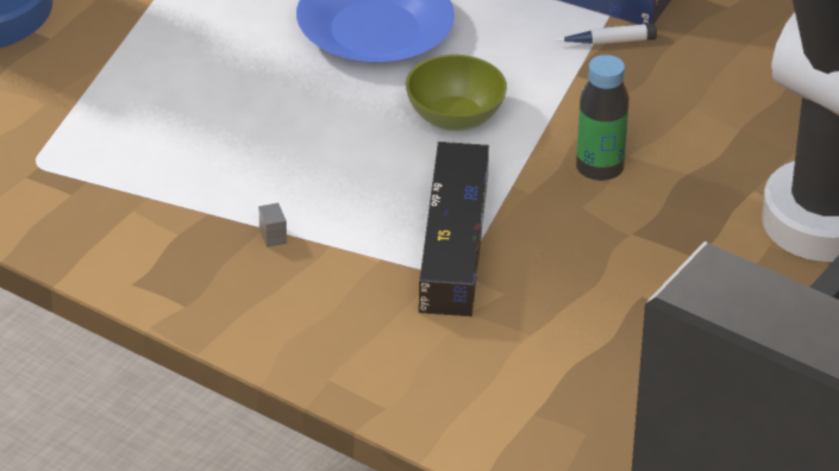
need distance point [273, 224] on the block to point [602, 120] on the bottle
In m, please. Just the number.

0.3

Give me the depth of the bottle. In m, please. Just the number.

2.95

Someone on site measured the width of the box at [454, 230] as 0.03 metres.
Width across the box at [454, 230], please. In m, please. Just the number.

0.03

